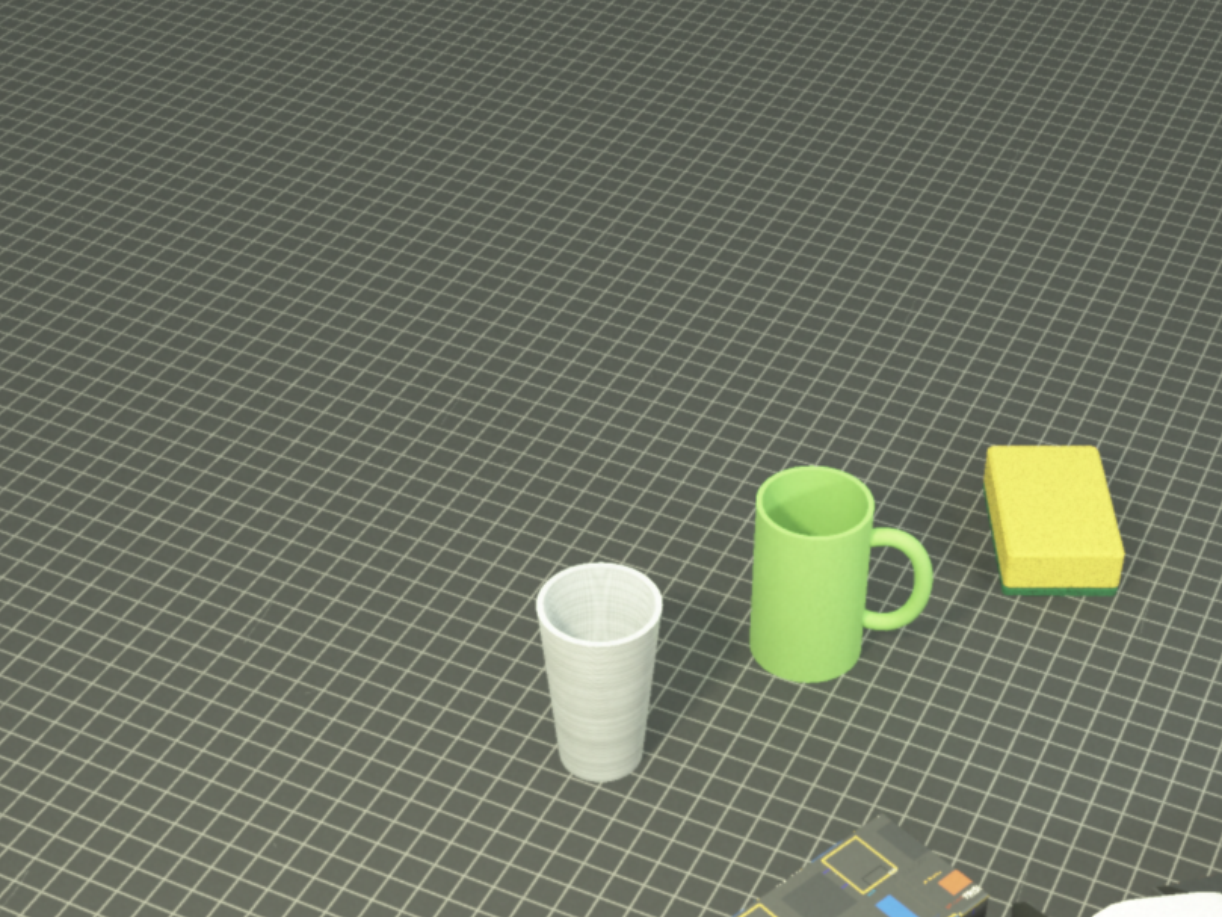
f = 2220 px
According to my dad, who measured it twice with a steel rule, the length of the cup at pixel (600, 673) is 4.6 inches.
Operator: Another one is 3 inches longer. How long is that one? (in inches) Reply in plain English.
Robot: Going by the figure you gave, it's 7.6 inches.
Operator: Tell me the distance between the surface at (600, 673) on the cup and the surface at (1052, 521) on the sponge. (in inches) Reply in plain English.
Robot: I get 13 inches.
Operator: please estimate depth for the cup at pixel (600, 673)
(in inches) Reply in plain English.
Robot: 44.6 inches from the camera.
